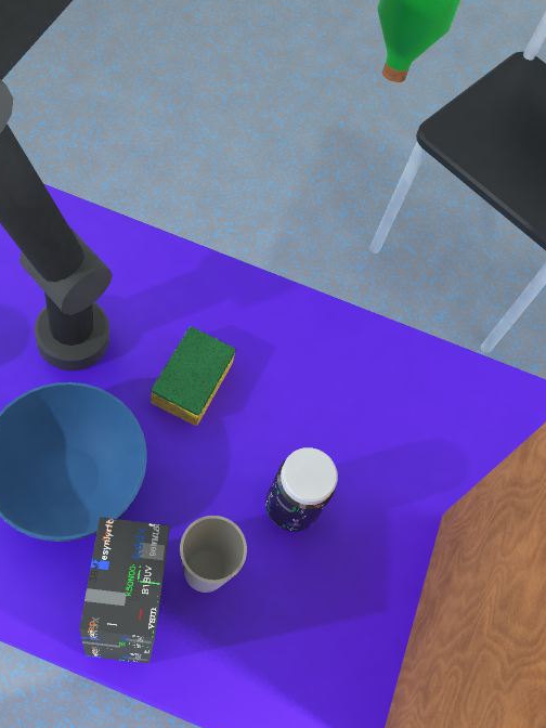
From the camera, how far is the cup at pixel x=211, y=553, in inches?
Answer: ~38.1 in.
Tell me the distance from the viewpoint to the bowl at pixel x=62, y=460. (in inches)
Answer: ~38.8 in.
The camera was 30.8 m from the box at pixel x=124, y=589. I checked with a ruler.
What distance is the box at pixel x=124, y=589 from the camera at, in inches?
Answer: 30.8 m can't be right. It looks like about 30.8 in.
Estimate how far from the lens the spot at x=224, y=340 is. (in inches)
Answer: ~42.7 in.
